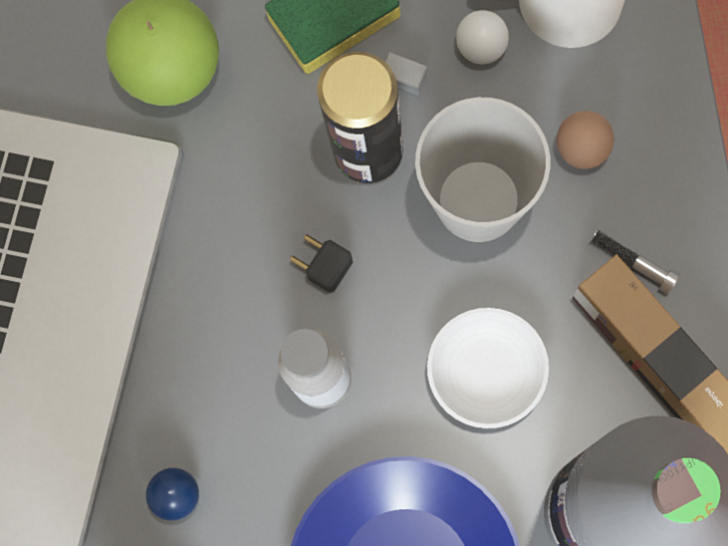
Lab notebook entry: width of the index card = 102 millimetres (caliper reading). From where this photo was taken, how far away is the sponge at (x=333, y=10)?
Approx. 959 millimetres.

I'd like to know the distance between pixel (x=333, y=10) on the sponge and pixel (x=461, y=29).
Approx. 99 millimetres.

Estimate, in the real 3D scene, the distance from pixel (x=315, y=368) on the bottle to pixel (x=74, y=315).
Approx. 226 millimetres.

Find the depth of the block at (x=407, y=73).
Approx. 953 millimetres.

